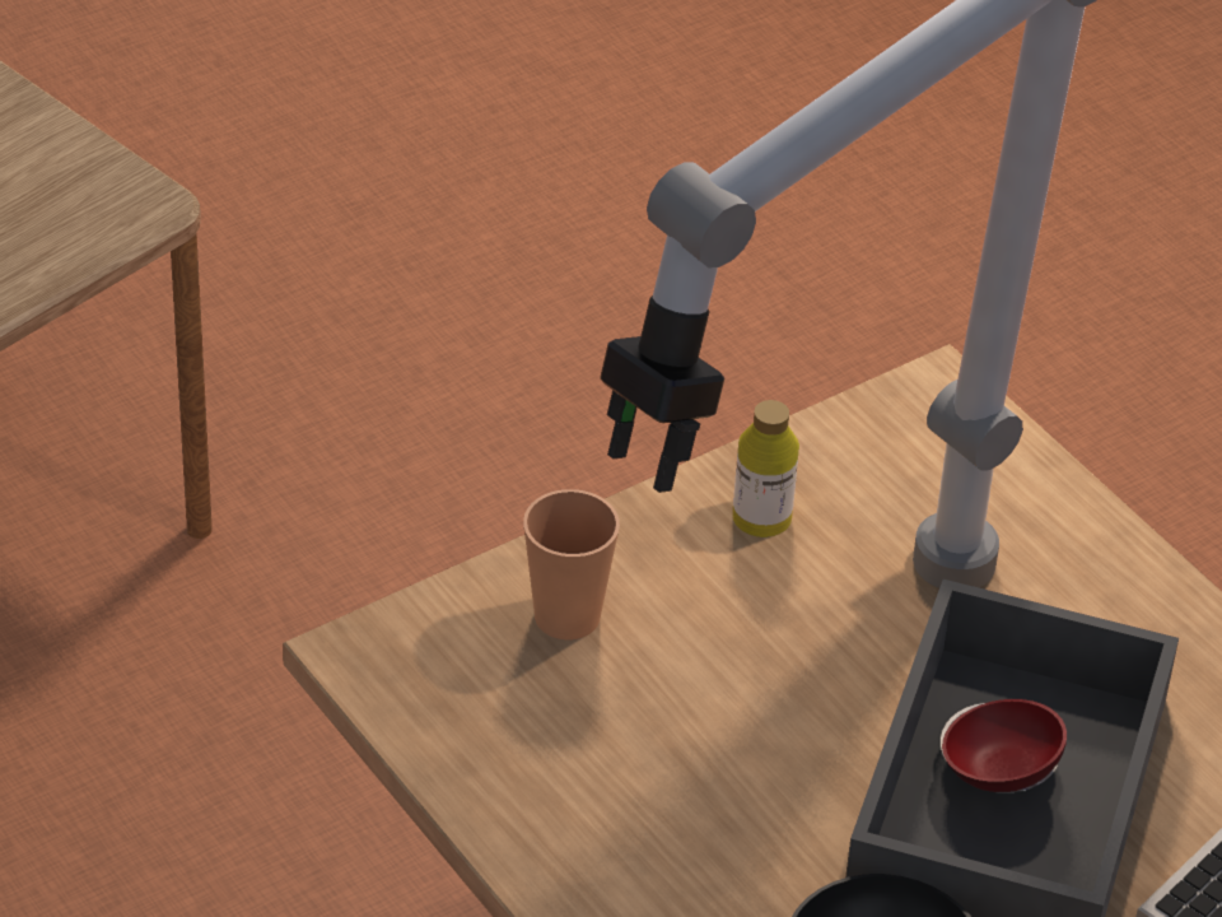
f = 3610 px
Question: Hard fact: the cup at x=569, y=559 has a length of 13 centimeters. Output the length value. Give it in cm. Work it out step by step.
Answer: Real size = 13.0 cm, as given
So the length is 13.0 cm.
